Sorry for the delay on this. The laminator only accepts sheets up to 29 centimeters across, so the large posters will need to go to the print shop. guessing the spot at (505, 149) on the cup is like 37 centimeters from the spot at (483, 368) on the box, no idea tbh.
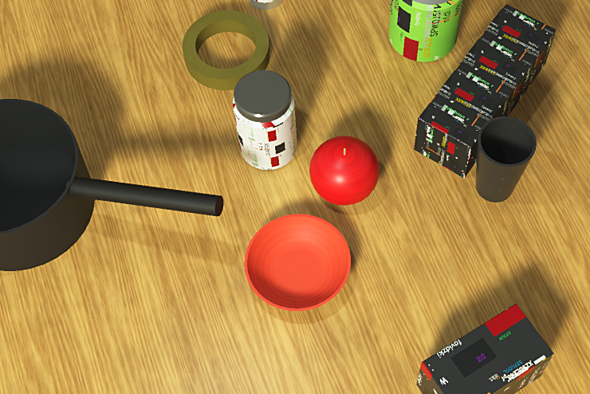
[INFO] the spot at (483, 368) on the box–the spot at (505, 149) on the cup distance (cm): 28
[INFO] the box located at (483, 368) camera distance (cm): 97
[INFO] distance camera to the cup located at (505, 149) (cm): 112
